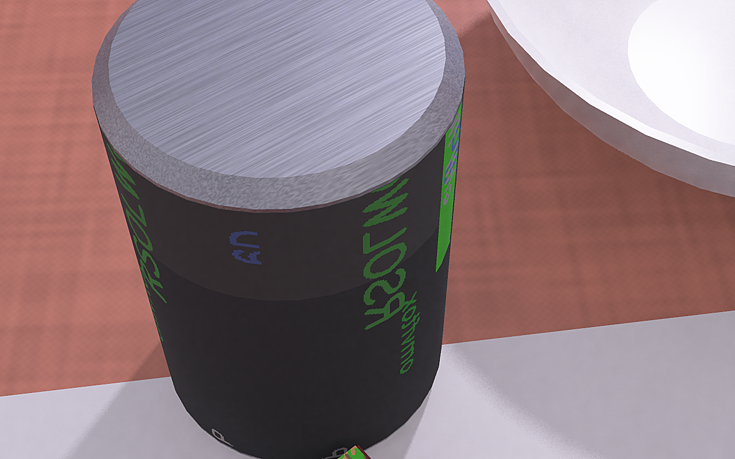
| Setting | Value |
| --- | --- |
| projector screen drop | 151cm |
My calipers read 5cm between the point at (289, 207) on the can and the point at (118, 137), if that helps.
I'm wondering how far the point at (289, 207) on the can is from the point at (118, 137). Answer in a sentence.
As the crow flies, the point at (289, 207) on the can to the point at (118, 137) is 5cm.
